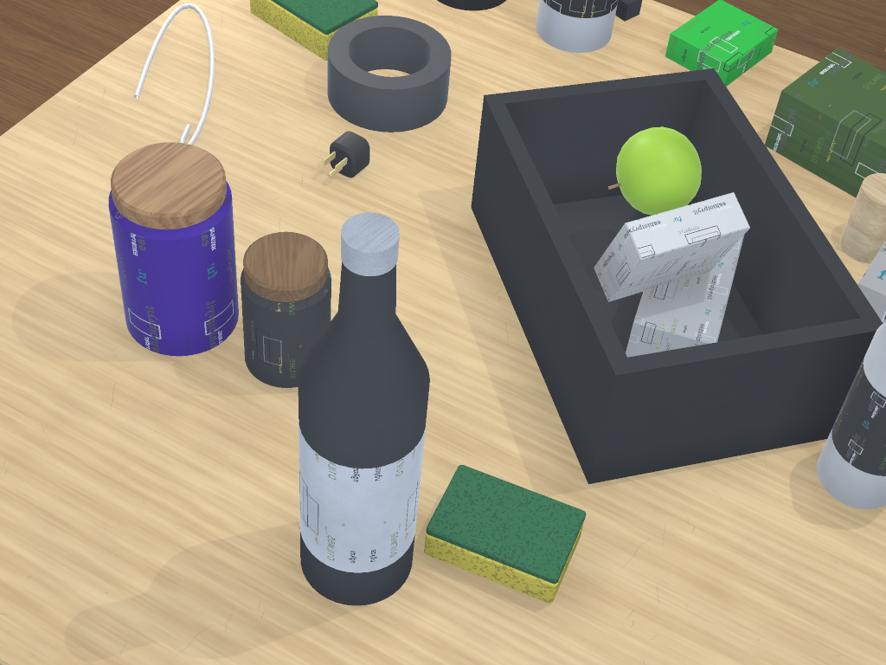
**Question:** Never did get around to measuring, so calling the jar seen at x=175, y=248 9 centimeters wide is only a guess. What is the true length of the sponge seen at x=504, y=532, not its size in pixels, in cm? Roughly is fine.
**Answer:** 10

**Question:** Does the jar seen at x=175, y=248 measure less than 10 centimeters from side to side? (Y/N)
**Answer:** Y

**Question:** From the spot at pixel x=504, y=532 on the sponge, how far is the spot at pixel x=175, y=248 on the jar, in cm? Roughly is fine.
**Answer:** 30

